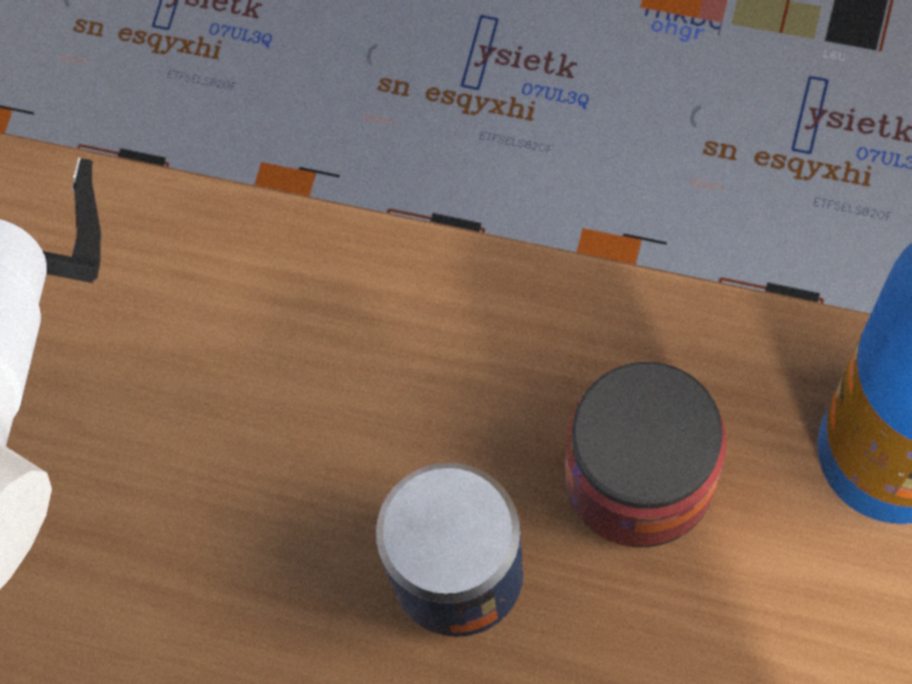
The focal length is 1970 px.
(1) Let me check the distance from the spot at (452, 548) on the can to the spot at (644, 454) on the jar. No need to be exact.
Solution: 11 centimeters
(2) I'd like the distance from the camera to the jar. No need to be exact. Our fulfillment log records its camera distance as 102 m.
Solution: 102 m can't be right. It looks like about 102 centimeters.
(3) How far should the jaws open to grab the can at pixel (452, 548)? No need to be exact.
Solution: 7 centimeters
